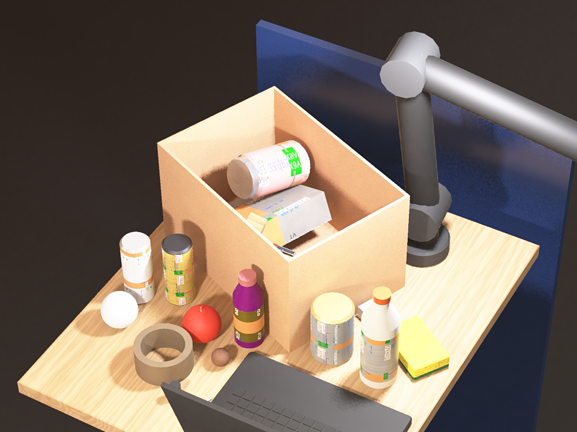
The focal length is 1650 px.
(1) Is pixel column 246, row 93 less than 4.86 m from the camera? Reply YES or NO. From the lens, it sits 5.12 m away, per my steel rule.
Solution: NO
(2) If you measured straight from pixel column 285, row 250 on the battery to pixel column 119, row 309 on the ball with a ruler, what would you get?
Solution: Straight line: 0.33 m.
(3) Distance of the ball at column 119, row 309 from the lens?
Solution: The camera is 3.04 m from the ball at column 119, row 309.
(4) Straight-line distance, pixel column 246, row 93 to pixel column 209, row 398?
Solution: I get 2.28 m.
